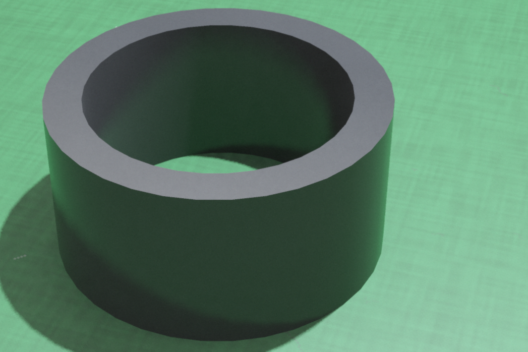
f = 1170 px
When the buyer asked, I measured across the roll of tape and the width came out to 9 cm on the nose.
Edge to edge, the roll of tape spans 9 cm.
